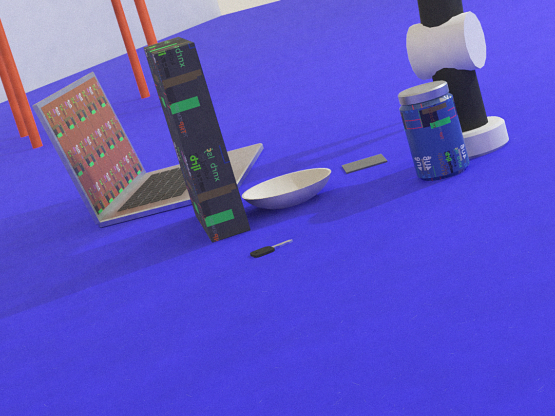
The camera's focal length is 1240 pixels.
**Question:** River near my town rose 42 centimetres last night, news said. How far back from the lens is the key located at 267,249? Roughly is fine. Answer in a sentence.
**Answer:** The key located at 267,249 has a depth from the camera of 153 centimetres.

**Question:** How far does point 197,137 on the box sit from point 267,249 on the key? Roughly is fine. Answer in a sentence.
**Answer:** The distance from point 267,249 on the key to point 197,137 on the box is 20 centimetres.

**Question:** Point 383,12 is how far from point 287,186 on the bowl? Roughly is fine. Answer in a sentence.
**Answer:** Between point 287,186 on the bowl and point 383,12, the distance is 251 centimetres.

